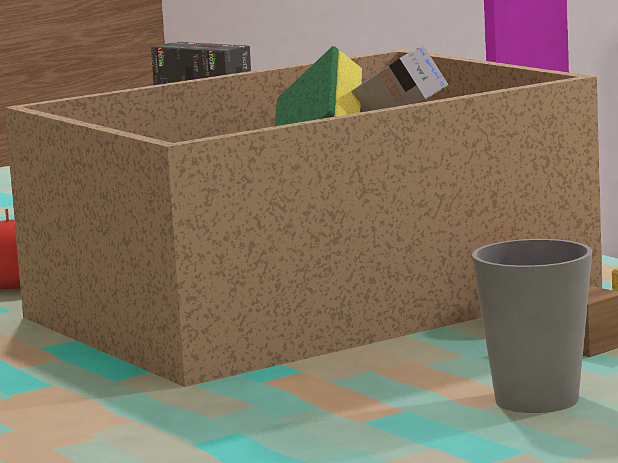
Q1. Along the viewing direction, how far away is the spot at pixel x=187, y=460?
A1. 130 cm

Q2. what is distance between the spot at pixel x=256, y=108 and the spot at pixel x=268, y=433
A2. 47 cm

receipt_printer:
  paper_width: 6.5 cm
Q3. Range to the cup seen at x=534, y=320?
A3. 133 cm

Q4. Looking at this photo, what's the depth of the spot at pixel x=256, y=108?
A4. 175 cm

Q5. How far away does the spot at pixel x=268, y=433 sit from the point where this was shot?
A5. 134 cm

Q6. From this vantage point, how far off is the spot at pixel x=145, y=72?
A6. 593 cm

